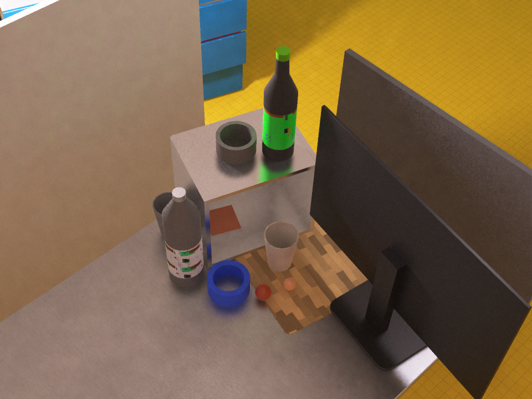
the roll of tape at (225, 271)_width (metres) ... 0.1
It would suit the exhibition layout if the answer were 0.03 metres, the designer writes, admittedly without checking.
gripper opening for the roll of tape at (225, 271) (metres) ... 0.1
